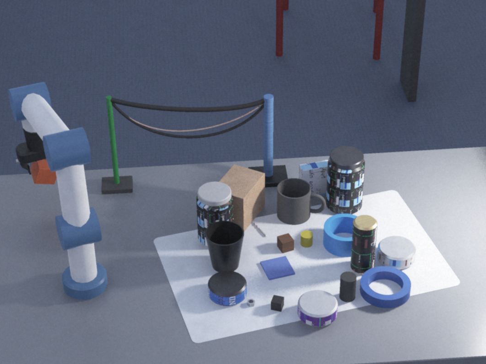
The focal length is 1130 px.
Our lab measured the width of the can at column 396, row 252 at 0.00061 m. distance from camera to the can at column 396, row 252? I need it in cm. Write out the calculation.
0.00061 m can't be right, so I'll go by the picture.
Actual size ≈ 8.3 cm
Edges: (377, 248), (415, 255)
Size in pixels = √((415 - 377)² + (255 - 248)²) = 39 px
Distance from the camera = focal length · actual size / size in pixels = 1130 · 8.3 / 39 = 240.5 cm
